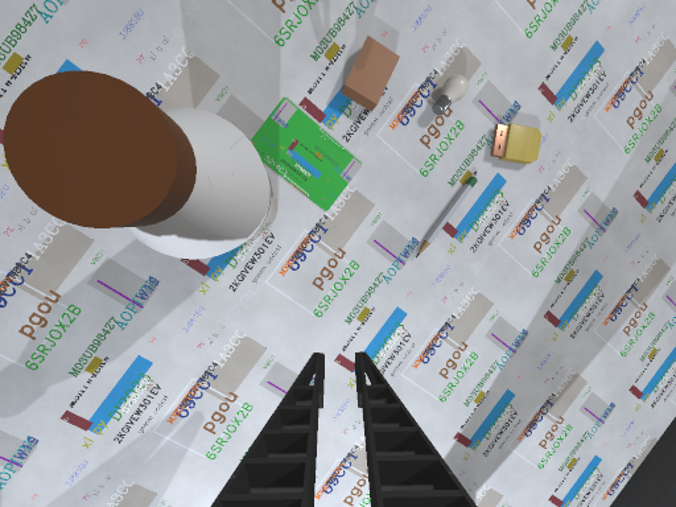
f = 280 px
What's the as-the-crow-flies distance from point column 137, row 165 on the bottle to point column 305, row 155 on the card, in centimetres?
around 19.7 centimetres

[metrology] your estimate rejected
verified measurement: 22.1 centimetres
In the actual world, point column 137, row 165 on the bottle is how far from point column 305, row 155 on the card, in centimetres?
22.1 centimetres

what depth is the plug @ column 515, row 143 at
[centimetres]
around 29.7 centimetres

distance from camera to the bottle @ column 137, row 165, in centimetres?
around 6.4 centimetres

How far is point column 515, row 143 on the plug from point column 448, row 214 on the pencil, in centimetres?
around 10.3 centimetres

